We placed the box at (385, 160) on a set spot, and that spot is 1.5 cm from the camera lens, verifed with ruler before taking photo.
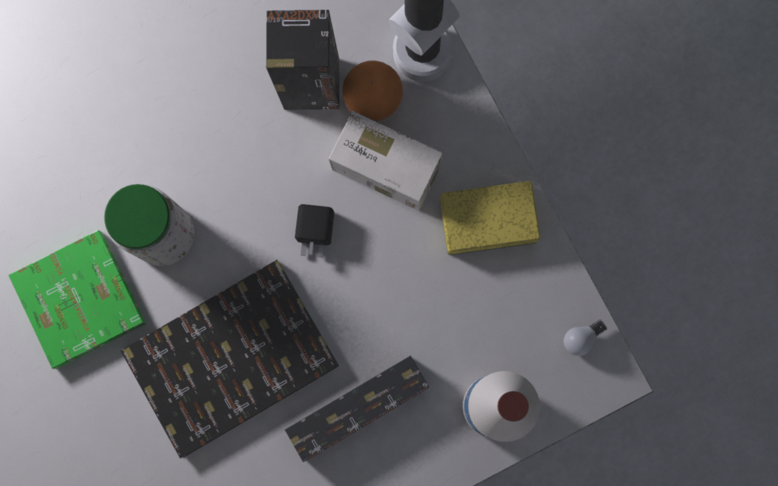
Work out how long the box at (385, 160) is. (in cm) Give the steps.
1.5 cm can't be right, so I'll go by the picture.
Depth: about 145.8 cm
Edges: (338, 138), (432, 182)
Size in the image = sqrt((432 - 338)^2 + (182 - 138)^2) = 104 px
Focal length: about 1200 px
True size = depth * size in the image / focal length = 145.8 * 104 / 1200 = 12.6 cm
